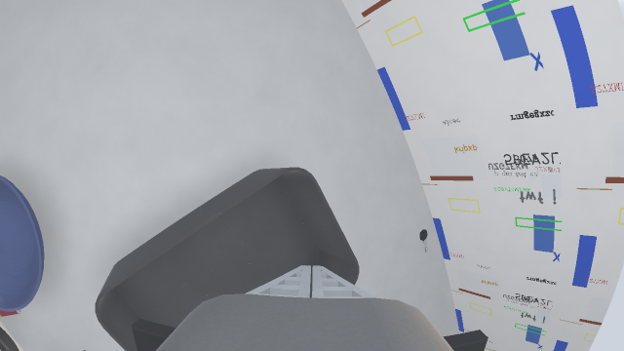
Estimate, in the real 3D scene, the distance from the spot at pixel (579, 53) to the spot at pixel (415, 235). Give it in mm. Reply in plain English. Roughly 394 millimeters.
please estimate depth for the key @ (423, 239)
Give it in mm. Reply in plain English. 446 millimeters or so.
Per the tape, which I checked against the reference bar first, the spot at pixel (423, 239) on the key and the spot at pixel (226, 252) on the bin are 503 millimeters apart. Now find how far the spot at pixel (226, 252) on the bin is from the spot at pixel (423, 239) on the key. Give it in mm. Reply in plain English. 503 millimeters
